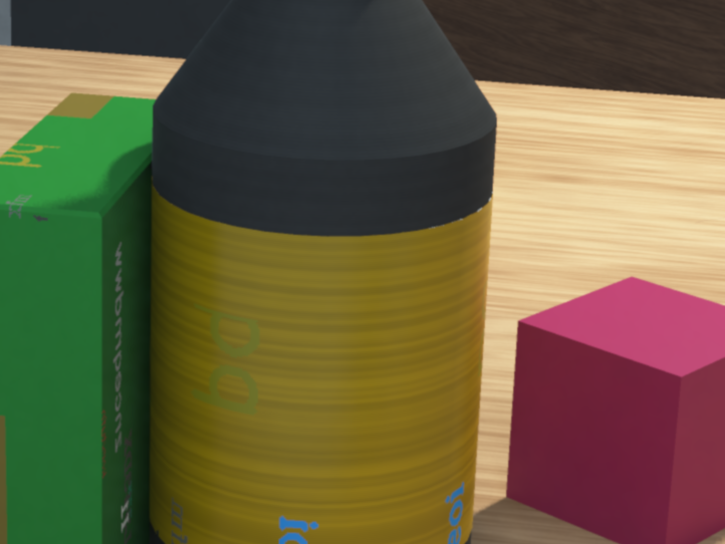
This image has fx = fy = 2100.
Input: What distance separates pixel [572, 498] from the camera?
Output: 46.7cm
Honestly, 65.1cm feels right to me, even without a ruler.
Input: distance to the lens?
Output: 46.7cm
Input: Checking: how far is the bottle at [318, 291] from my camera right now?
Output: 38.4cm
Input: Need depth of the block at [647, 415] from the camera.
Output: 44.7cm
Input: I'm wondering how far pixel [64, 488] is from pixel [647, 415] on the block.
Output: 12.7cm
